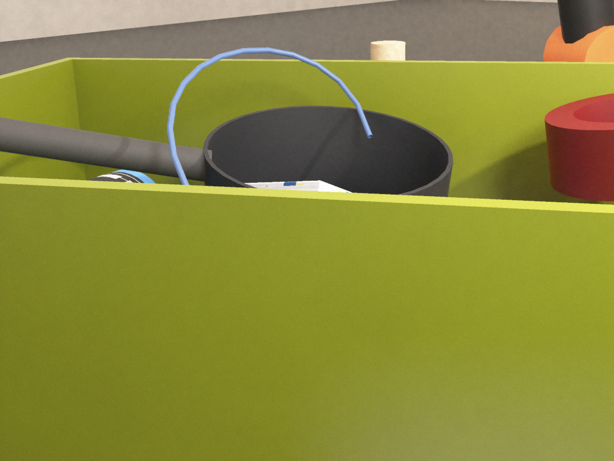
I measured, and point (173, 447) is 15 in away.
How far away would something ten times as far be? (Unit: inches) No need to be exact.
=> 150 in
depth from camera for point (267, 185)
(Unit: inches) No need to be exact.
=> 22 in
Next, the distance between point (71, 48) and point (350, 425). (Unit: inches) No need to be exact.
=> 100 in
